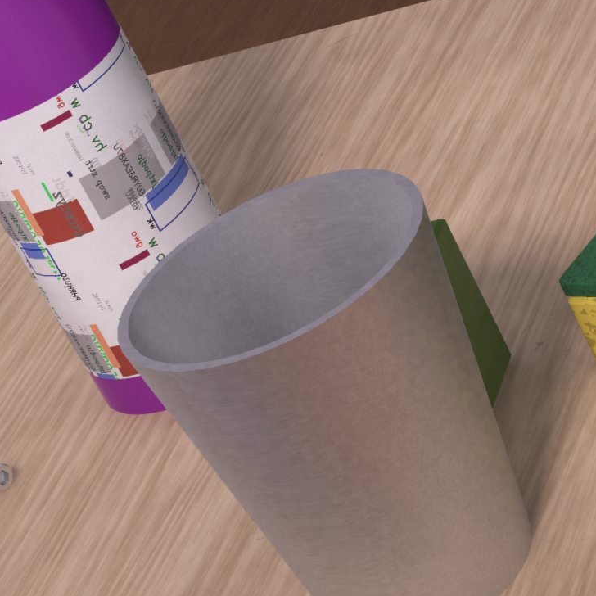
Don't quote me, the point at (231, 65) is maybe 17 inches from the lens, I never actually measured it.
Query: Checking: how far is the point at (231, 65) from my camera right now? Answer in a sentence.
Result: That's 41.7 inches.
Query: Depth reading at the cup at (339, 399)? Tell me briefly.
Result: Roughly 24.3 inches.
